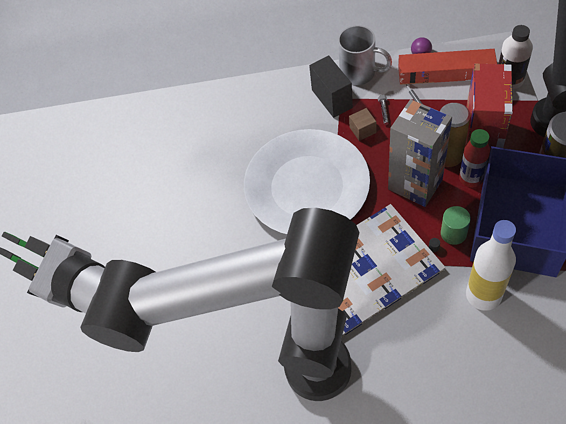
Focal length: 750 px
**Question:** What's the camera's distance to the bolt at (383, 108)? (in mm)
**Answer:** 1479

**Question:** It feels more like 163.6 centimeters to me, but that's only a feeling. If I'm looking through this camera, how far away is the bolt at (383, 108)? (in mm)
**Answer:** 1479

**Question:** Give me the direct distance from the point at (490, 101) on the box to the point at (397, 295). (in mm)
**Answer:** 364

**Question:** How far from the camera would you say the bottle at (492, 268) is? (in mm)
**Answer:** 1140

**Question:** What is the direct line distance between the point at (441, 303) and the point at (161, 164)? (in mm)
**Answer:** 599

